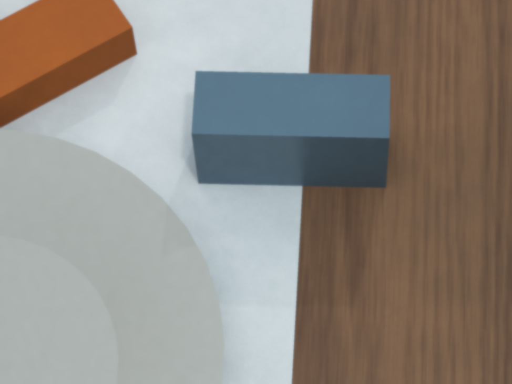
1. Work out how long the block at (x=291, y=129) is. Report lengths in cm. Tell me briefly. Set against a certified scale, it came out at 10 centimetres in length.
It's 10cm long.
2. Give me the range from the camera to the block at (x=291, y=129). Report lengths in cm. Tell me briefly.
91.5cm from the camera.
